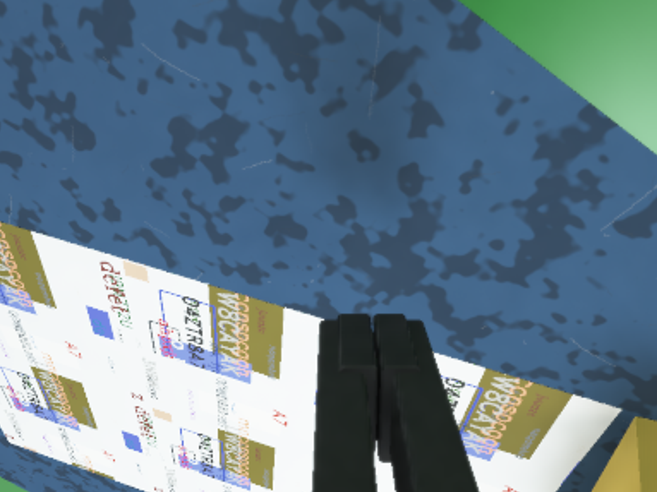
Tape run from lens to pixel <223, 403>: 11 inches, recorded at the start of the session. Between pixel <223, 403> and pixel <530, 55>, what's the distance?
8.2 inches
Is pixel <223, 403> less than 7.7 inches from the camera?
No
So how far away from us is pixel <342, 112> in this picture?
6.3 inches
